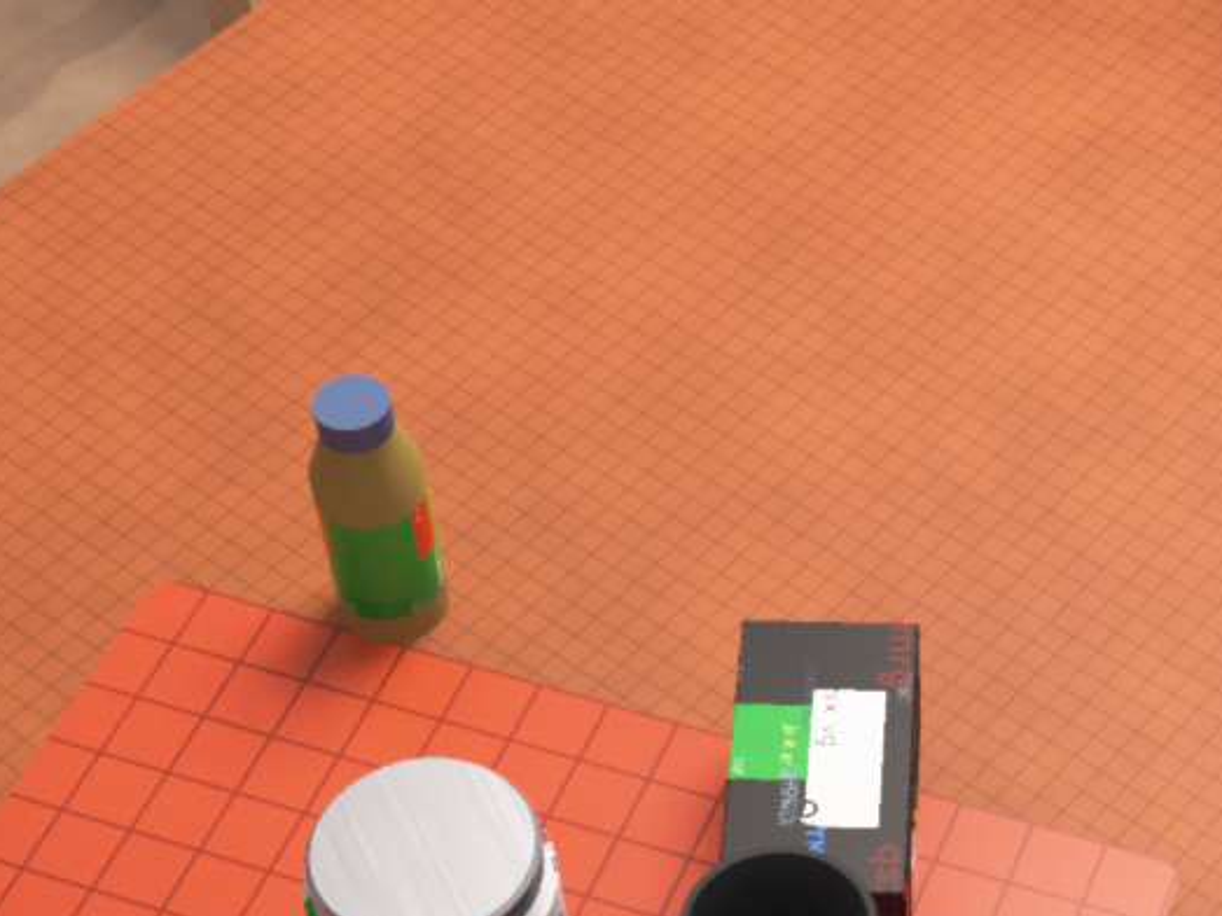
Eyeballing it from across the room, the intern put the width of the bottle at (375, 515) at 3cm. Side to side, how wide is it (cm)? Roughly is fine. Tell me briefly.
It measures about 4cm.
